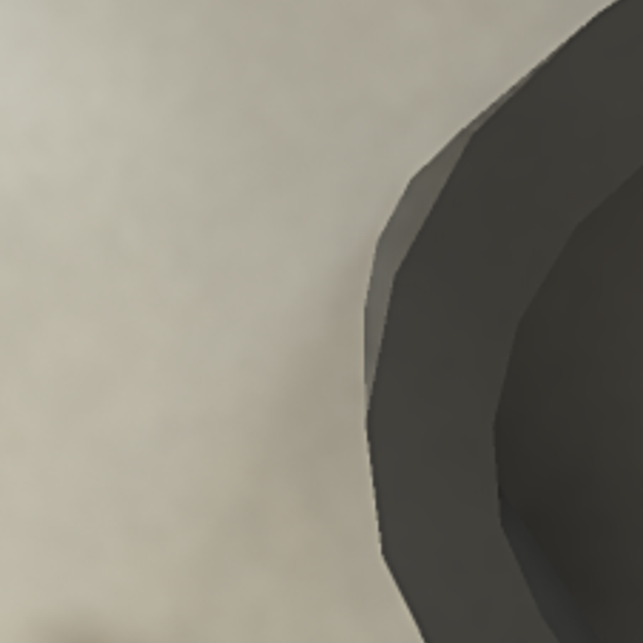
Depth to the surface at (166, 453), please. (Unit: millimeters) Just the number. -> 121
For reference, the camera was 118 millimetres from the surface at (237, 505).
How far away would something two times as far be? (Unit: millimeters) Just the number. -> 236
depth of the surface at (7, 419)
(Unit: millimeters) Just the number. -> 118
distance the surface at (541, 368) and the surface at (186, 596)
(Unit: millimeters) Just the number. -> 57
